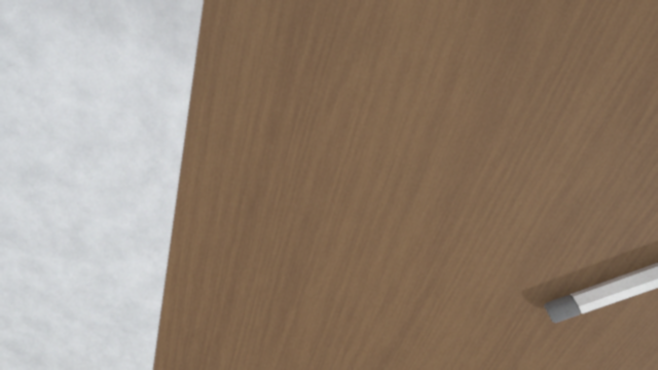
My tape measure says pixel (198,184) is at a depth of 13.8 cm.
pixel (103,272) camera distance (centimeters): 77.9
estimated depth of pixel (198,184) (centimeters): 13.8
